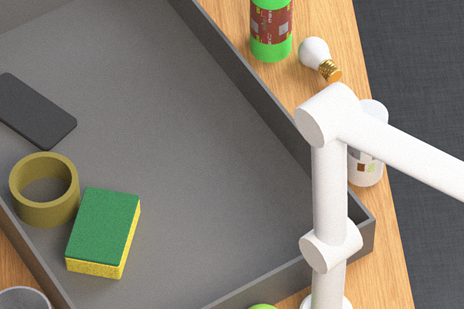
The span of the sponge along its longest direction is 0.12m.
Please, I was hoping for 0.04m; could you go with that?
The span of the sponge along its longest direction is 0.12m.
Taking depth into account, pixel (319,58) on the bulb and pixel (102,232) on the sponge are 0.42m apart.
